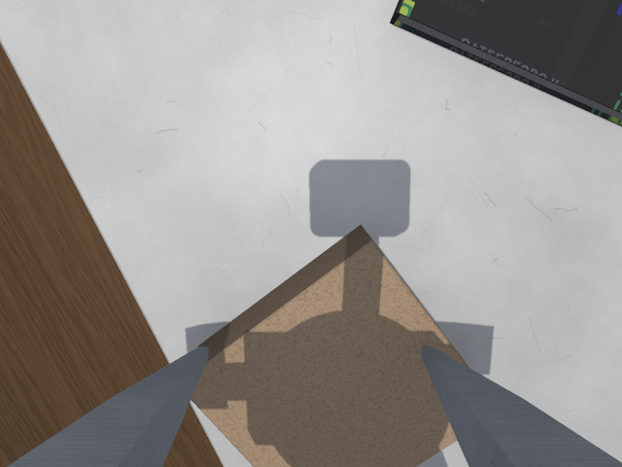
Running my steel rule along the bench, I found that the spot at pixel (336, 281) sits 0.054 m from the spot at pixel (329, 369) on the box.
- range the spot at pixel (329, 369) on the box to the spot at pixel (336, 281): 0.054 m
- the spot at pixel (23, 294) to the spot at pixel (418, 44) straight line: 1.828 m
